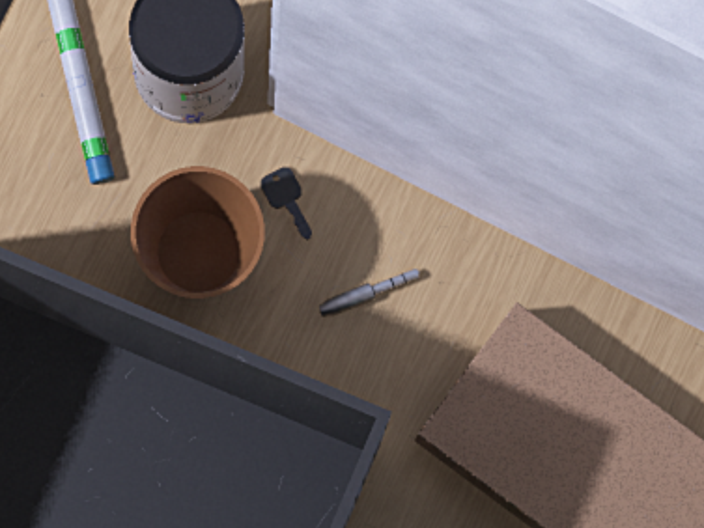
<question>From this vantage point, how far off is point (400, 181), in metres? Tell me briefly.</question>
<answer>The camera is separated from point (400, 181) by 2.28 m.</answer>
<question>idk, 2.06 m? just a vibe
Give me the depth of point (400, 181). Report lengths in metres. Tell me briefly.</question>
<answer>The z-distance from the camera to point (400, 181) is 2.28 m.</answer>
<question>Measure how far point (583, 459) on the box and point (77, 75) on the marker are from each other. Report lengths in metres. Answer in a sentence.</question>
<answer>Measured point to point, point (583, 459) on the box and point (77, 75) on the marker are 0.38 m apart.</answer>
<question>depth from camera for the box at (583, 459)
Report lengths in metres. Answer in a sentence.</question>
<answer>The camera sees the box at (583, 459) at a depth of 2.22 m.</answer>
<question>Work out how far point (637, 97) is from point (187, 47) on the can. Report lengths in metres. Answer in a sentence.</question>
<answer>A straight line from point (187, 47) on the can to point (637, 97) would be 0.42 m long.</answer>
